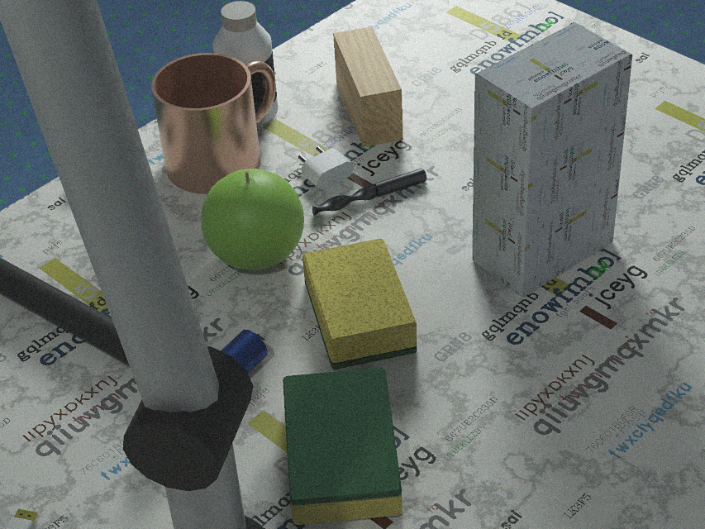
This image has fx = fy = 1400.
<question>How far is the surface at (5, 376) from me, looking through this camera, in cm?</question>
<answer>about 105.5 centimetres</answer>
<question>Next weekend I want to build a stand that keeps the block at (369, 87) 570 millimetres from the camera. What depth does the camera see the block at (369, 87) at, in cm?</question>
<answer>about 121.6 centimetres</answer>
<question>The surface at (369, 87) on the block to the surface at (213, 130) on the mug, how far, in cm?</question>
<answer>about 14.8 centimetres</answer>
